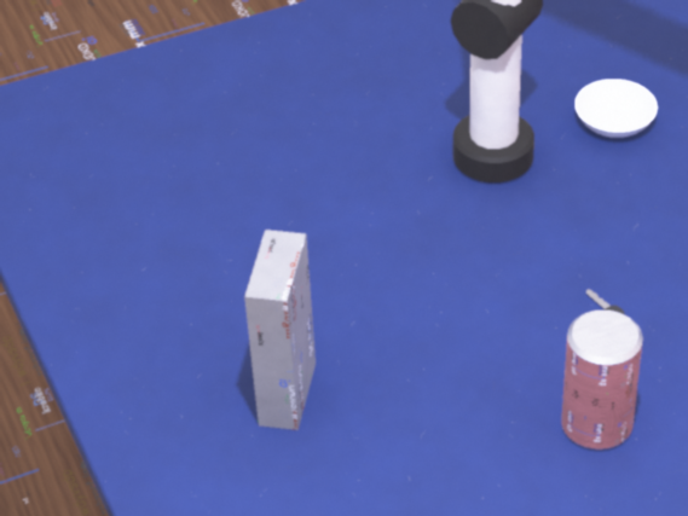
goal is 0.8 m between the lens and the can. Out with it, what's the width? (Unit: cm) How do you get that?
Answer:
Depth ≈ 166.3 cm
Edges: (565, 376), (637, 382)
Apparent span = √((637 - 565)² + (382 - 376)²) = 72 px
Focal length ≈ 1880 px
True span = depth × apparent span / focal length = 166.3 × 72 / 1880 = 6.4 cm
